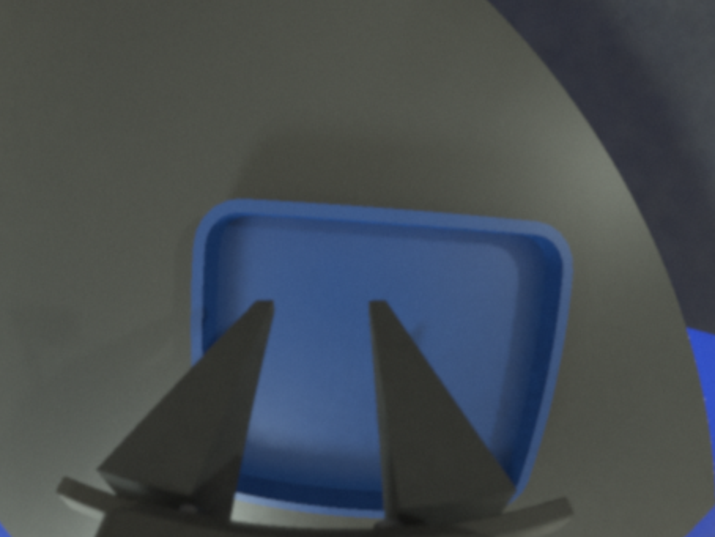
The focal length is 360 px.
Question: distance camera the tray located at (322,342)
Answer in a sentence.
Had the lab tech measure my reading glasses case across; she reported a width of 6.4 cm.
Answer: Its depth is about 21 cm.

